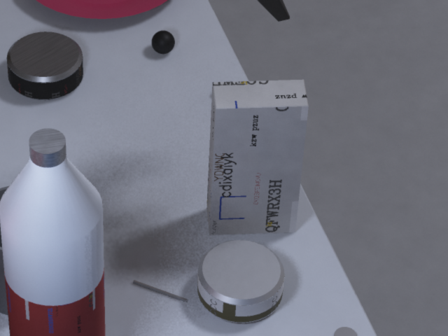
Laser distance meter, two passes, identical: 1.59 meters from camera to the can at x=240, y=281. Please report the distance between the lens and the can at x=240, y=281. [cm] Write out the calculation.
Distance from the camera = 159.0 cm, as given
So the depth is 159.0 cm.
